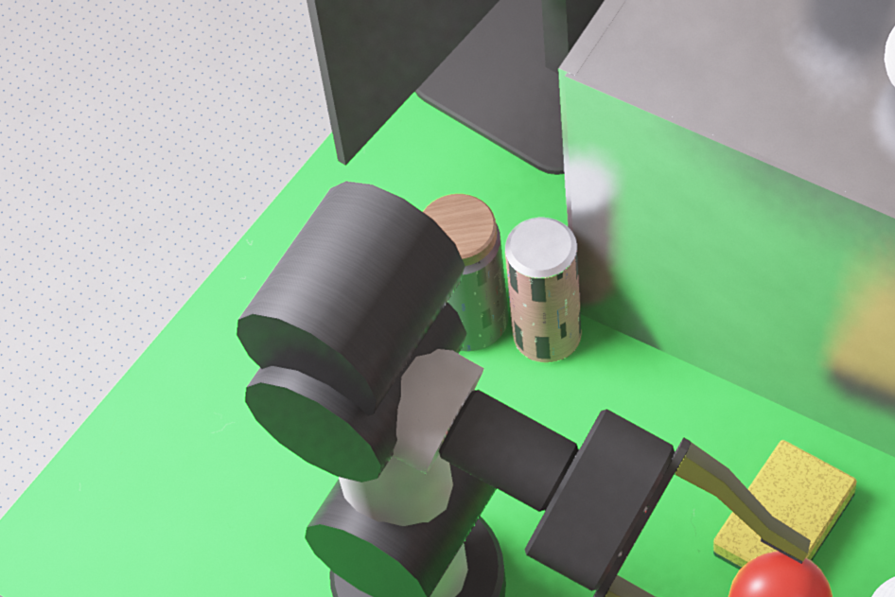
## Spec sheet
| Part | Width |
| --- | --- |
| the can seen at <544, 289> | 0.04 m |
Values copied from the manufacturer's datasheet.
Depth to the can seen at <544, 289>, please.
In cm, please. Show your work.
Physical size ≈ 4.0 cm (your figure)
Endpoints: (509, 292), (578, 288)
Size in pixels = √((578 − 509)² + (292 − 288)²) = 69 px
Focal length ≈ 2510 px
Depth = focal length × physical size / size in pixels = 2510 × 4.0 / 69 = 145.5 cm
